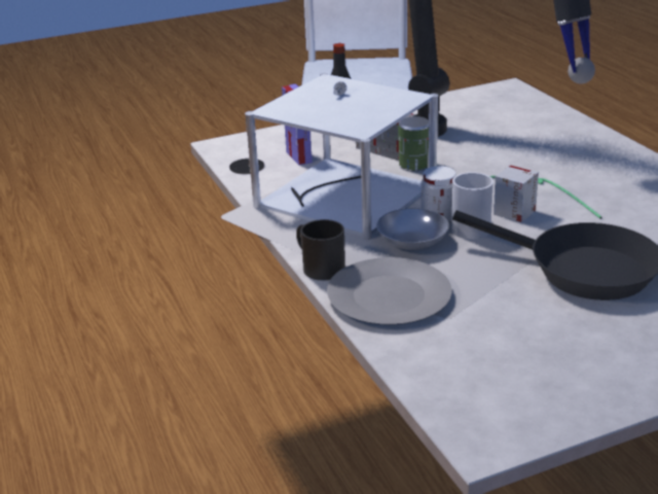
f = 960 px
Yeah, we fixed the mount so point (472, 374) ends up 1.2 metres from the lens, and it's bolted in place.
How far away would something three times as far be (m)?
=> 3.6 metres.
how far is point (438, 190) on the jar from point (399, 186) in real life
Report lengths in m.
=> About 0.16 metres.
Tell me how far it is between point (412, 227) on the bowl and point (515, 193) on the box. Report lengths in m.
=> About 0.17 metres.
